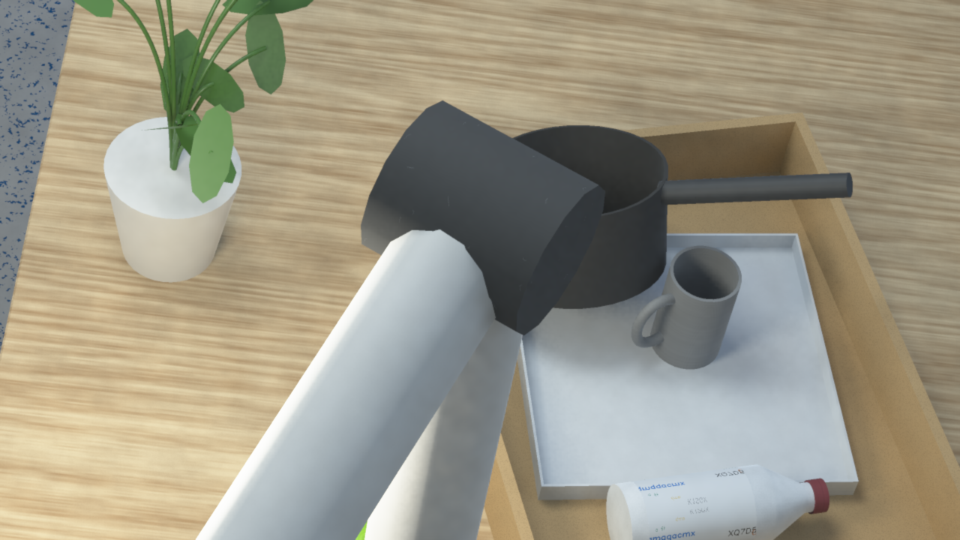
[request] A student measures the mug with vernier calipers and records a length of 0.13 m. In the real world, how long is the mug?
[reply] 0.13 m
